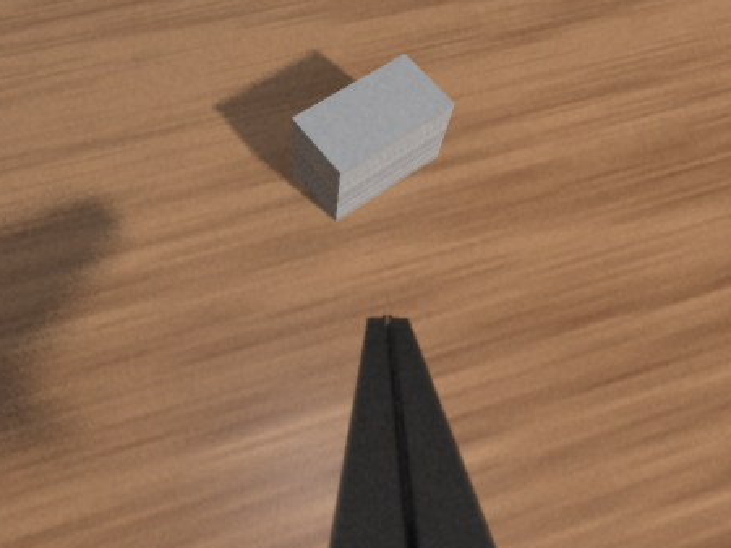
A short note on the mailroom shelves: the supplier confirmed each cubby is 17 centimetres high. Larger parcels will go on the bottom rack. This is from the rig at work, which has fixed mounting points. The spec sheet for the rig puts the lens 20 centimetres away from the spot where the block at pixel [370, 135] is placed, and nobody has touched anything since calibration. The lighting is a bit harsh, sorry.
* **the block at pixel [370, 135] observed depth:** 20 centimetres.
